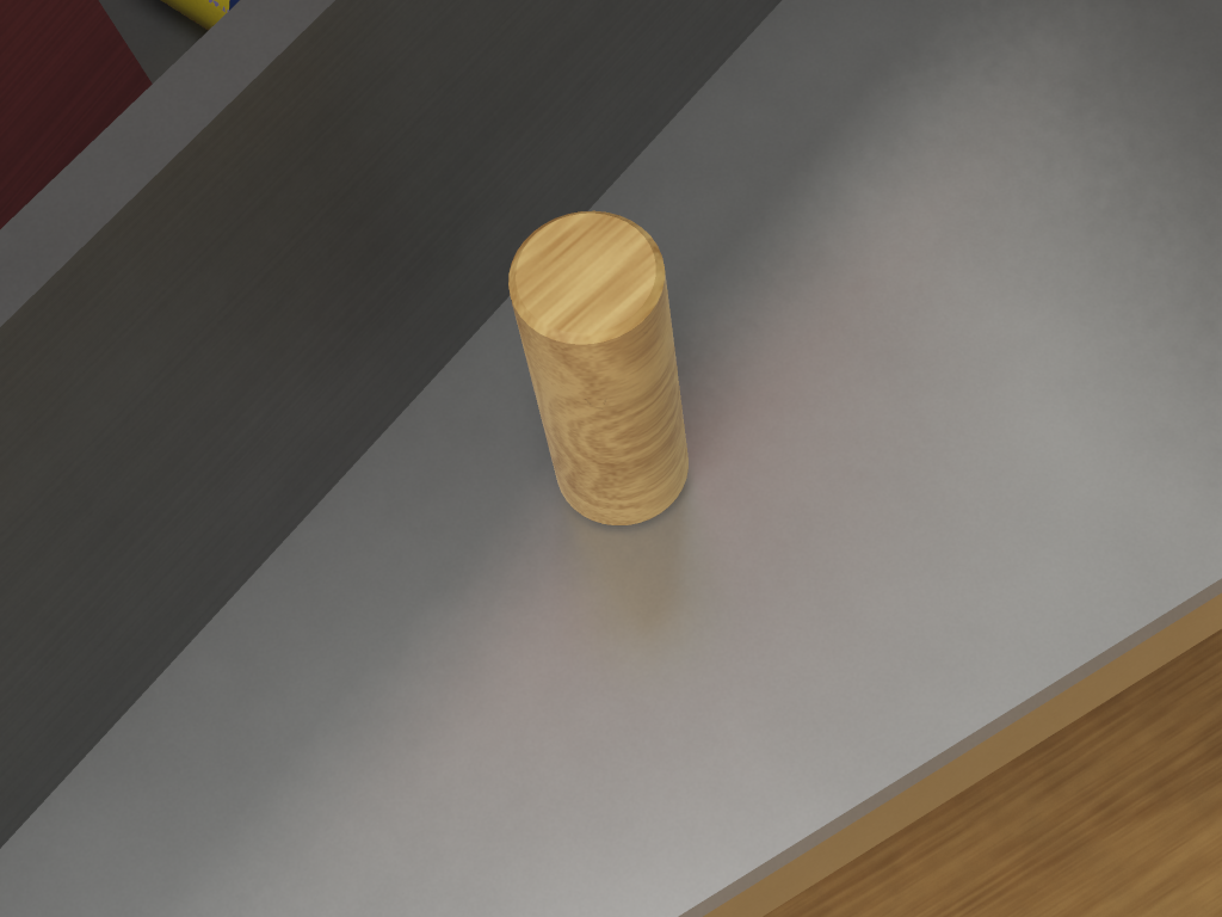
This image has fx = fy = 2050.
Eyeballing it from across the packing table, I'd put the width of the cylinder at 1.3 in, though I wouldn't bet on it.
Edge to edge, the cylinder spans 1.1 in.
